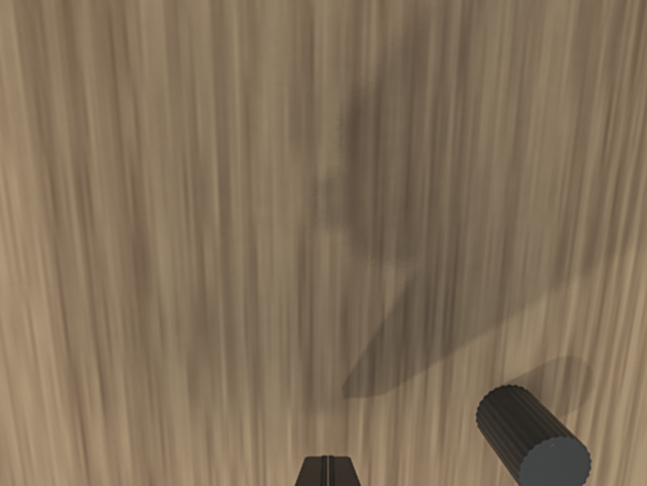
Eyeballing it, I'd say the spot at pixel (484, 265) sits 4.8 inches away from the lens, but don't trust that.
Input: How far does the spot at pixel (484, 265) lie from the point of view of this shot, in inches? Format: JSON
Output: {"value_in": 5.4}
